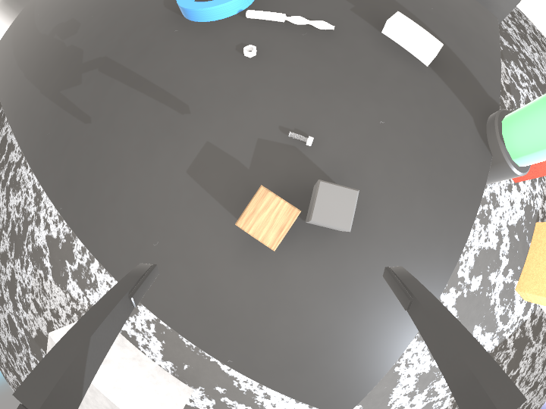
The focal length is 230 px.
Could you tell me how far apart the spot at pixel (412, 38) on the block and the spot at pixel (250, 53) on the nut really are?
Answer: 0.187 m or so.
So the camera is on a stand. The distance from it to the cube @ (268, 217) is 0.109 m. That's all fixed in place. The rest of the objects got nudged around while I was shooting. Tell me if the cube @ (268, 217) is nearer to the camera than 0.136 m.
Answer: yep
